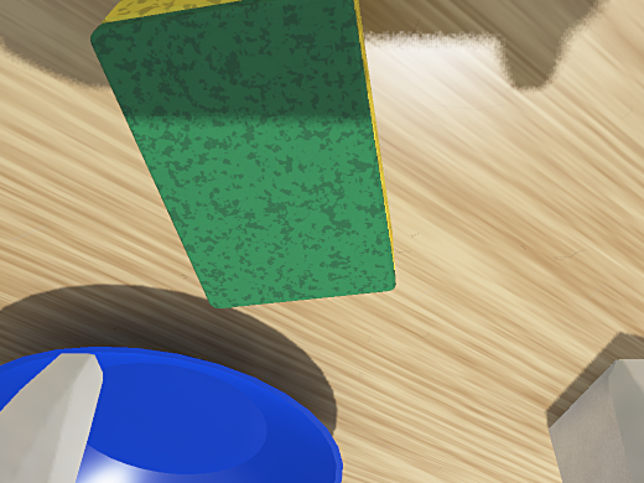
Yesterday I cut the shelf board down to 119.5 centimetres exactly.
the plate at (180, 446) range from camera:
29.2 centimetres
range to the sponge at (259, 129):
14.7 centimetres
